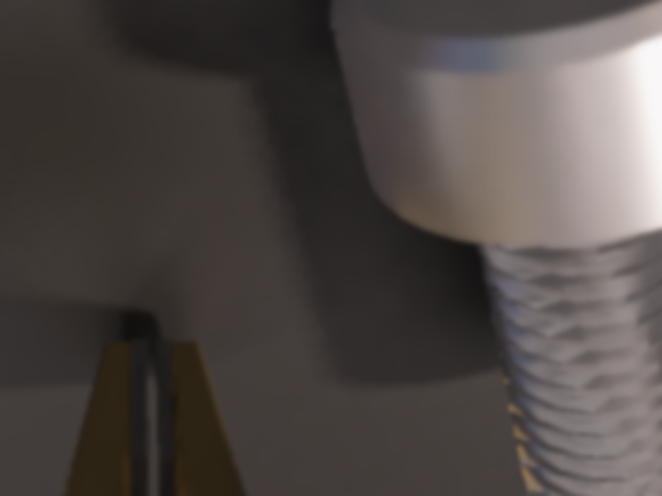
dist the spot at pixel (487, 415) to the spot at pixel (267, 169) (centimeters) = 4.8
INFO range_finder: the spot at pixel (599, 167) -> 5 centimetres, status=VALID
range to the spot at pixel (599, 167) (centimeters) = 5
